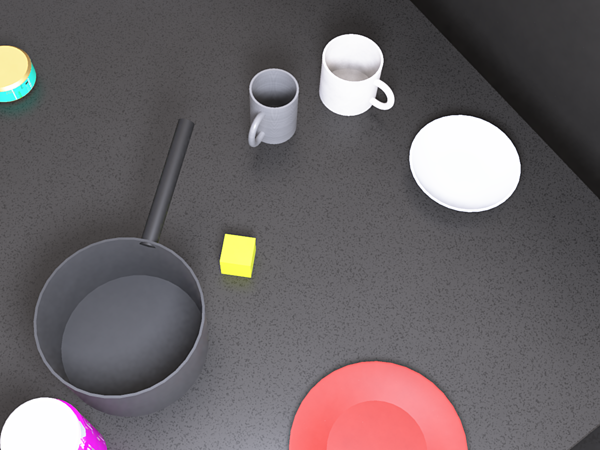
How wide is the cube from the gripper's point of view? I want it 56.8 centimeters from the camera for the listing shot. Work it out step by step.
Depth ≈ 103.5 cm
Edge pixels: (221, 253), (254, 258)
Size in the image = √((254 − 221)² + (258 − 253)²) = 33 px
Focal length ≈ 770 px
Physical size = depth × size in the image ÷ focal length = 103.5 × 33 ÷ 770 = 4.4 cm
